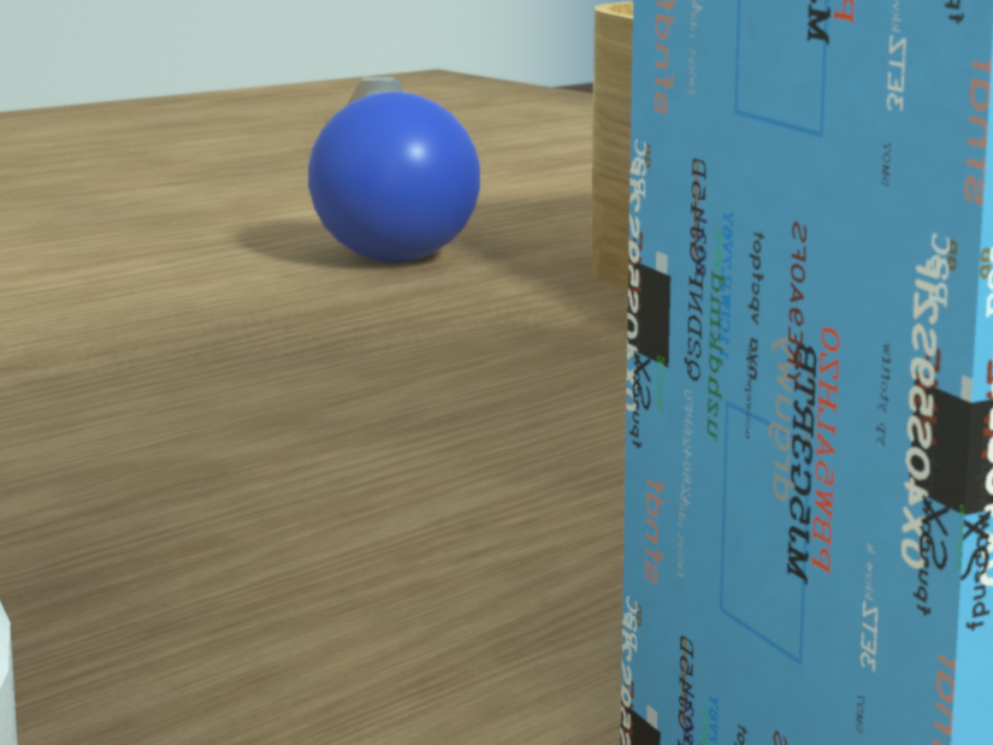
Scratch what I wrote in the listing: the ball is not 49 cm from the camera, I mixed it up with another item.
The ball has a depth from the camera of 46.8 cm.
